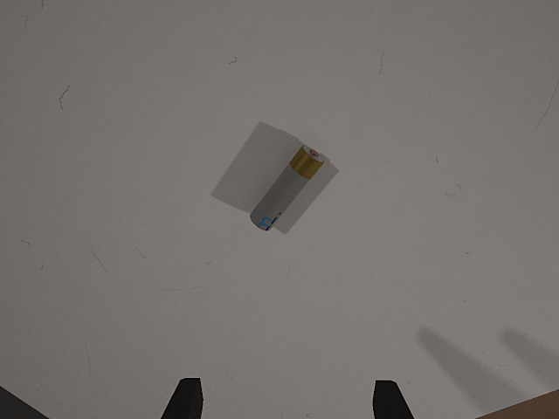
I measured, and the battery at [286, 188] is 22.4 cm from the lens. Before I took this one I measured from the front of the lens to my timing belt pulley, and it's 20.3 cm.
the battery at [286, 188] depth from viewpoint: 22.4 cm
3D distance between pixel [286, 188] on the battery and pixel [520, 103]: 13.2 cm
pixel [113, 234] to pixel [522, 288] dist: 27.8 cm
